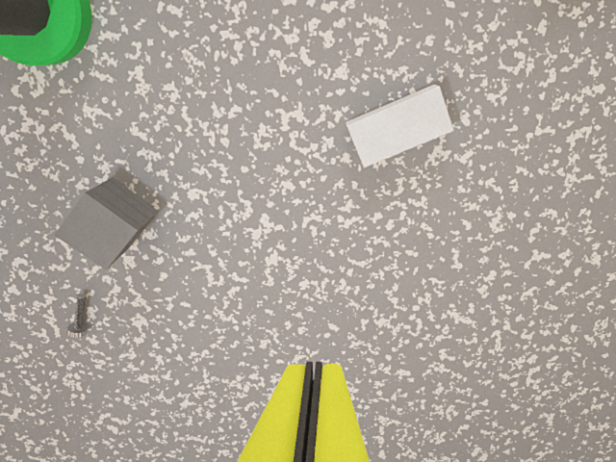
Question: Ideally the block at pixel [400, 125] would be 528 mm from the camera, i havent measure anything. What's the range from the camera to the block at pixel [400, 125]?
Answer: About 385 mm.

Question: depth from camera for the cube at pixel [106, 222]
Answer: About 402 mm.

